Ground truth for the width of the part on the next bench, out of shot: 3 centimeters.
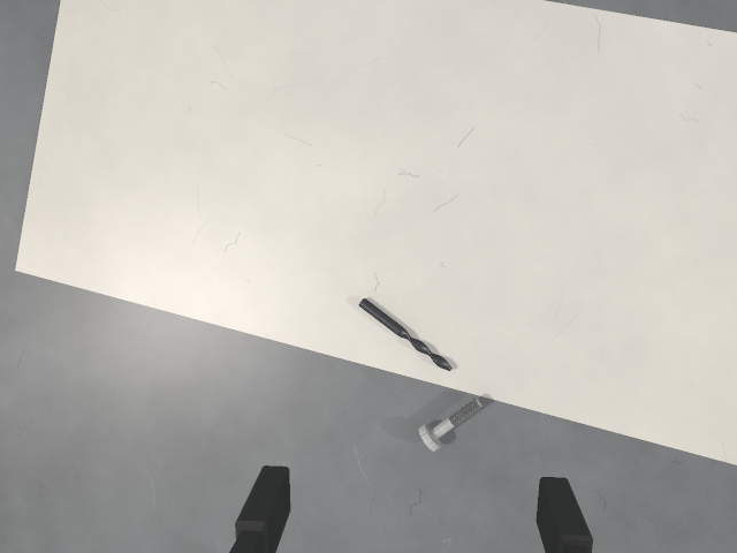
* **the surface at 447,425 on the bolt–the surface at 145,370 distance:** 18 centimeters.
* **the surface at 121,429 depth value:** 35 centimeters.
